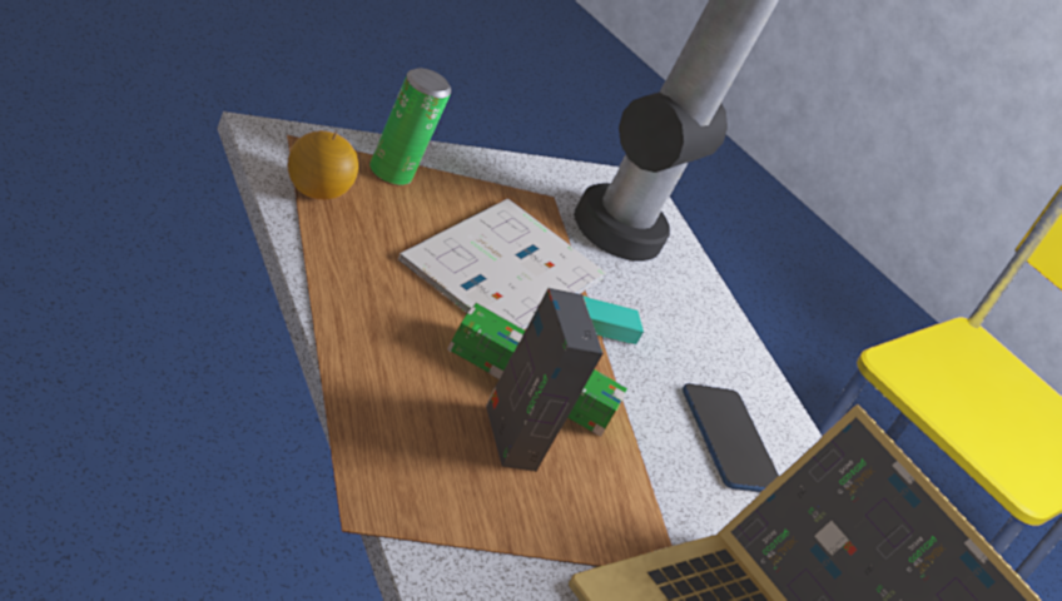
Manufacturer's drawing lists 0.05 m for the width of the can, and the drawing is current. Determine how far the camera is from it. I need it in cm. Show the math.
Physical size ≈ 5.0 cm, as given
Endpoints: (389, 118), (430, 136)
Size in the image = √((430 − 389)² + (136 − 118)²) = 45 px
Focal length ≈ 1630 px
Depth = focal length × physical size / size in the image = 1630 × 5.0 / 45 = 181.1 cm
